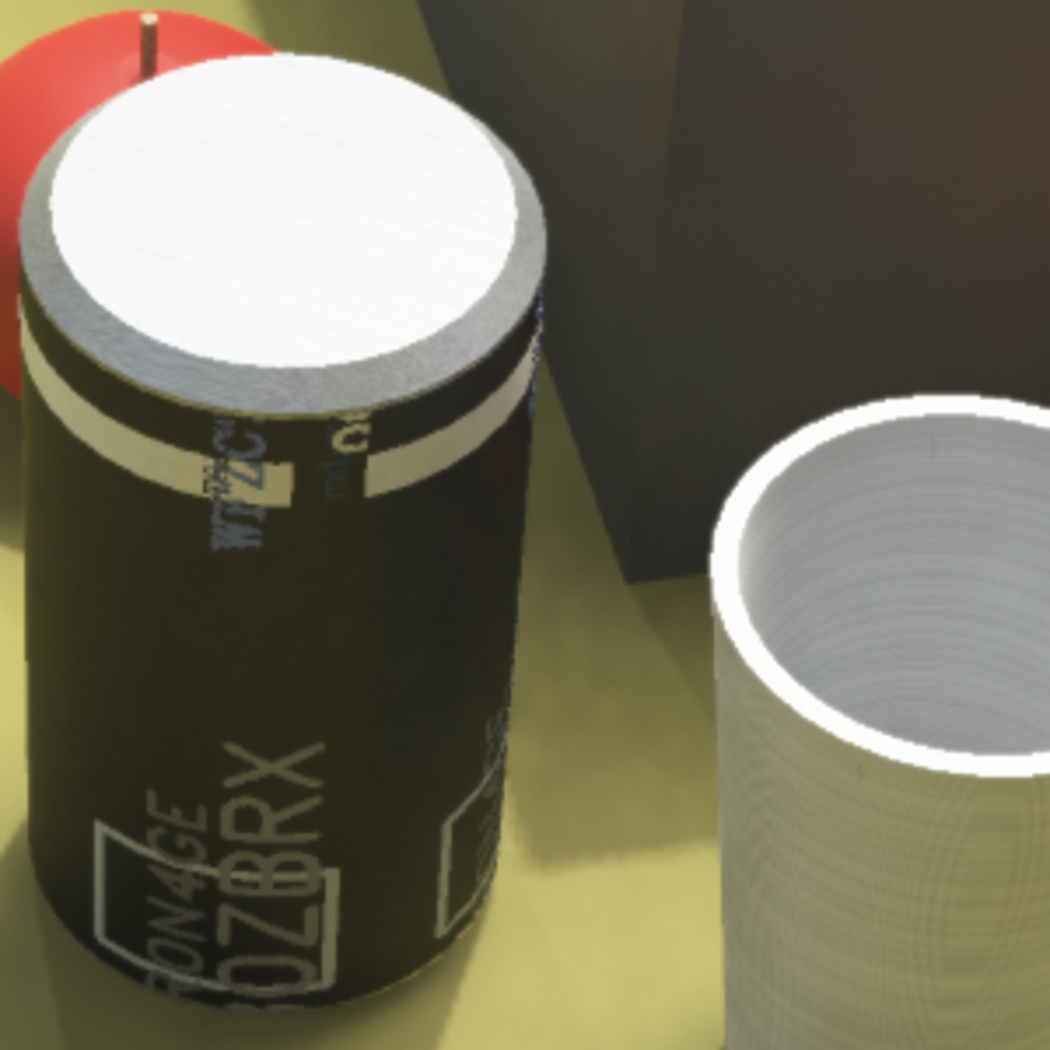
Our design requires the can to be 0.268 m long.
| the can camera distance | 0.671 m |
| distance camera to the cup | 0.664 m |
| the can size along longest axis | 0.132 m |
